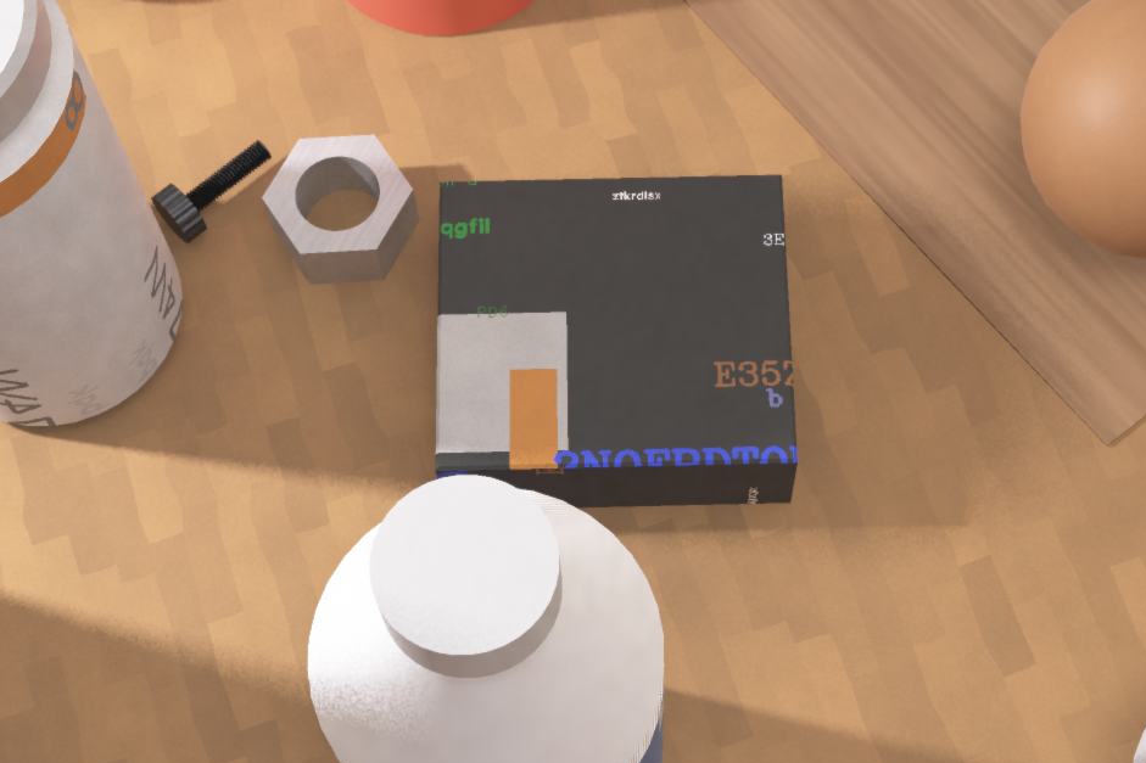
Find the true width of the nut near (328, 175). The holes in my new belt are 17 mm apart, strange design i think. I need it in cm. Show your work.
Depth ≈ 52.3 cm
Edges: (285, 247), (399, 170)
Size in pixels = √((399 − 285)² + (247 − 170)²) = 138 px
Focal length ≈ 2140 px
True size = depth × size in pixels ÷ focal length = 52.3 × 138 ÷ 2140 = 3.4 cm
